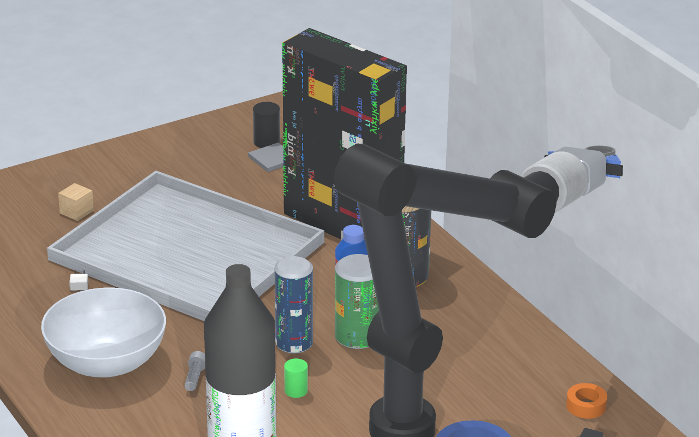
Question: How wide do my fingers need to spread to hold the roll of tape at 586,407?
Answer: approximately 5 cm

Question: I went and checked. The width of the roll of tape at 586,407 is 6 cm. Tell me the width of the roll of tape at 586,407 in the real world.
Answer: 6 cm

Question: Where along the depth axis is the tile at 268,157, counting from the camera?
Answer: approximately 378 cm

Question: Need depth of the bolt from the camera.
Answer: approximately 320 cm

